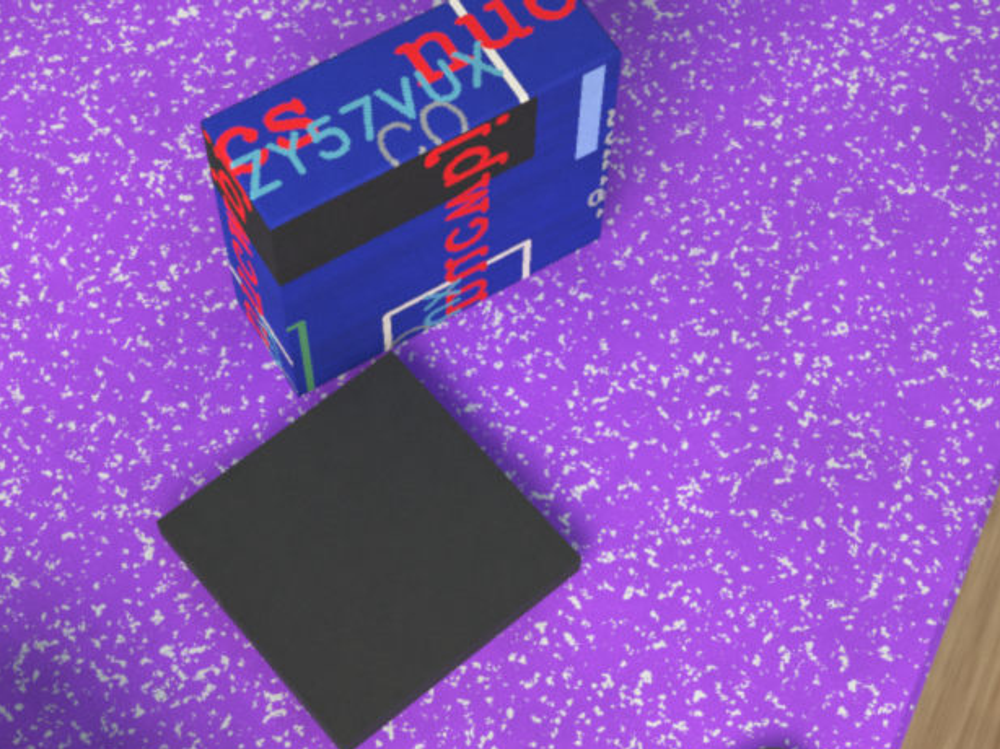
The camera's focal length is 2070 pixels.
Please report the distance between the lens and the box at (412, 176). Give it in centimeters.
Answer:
40.9
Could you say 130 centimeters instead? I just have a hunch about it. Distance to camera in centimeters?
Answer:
40.9
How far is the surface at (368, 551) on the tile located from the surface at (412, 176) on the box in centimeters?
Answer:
8.3
